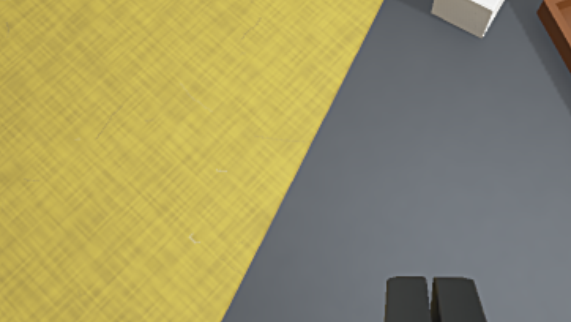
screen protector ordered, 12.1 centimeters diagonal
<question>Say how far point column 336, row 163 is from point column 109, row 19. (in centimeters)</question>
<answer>15.5 centimeters</answer>
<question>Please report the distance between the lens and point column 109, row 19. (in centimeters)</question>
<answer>36.5 centimeters</answer>
